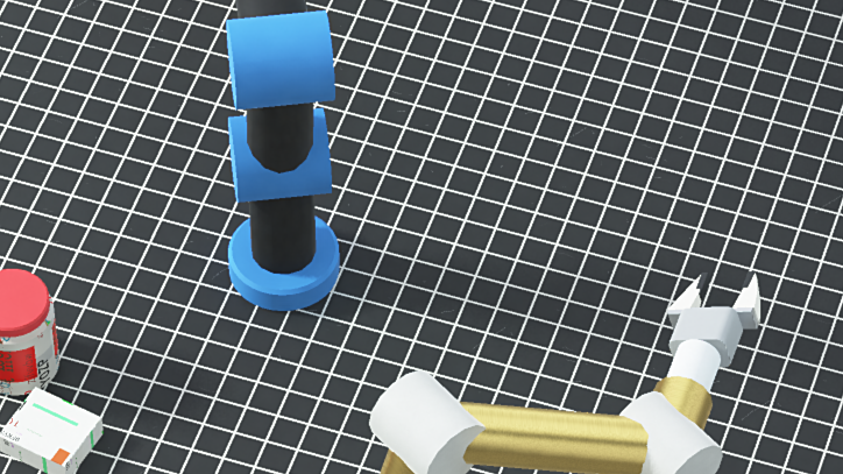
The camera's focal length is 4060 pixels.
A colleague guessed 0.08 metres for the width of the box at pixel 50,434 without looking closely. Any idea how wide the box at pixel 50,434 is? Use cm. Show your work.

Distance from the camera ≈ 413.4 cm
Edge pixels: (13, 416), (87, 451)
Span in pixels = √((87 - 13)² + (451 - 416)²) = 82 px
Physical span = distance from the camera × span in pixels / focal length = 413.4 × 82 / 4060 = 8.3 cm
